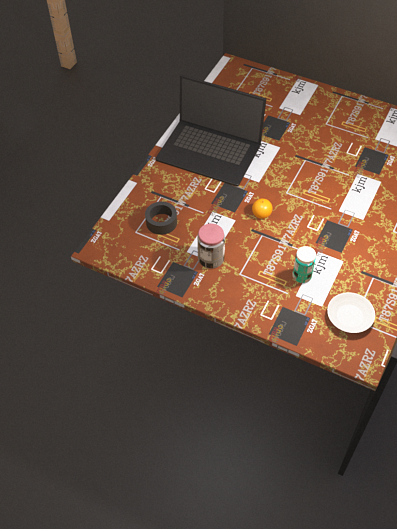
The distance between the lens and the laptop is 2.59 metres.
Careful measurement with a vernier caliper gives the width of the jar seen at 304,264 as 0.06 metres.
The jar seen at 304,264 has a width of 0.06 metres.
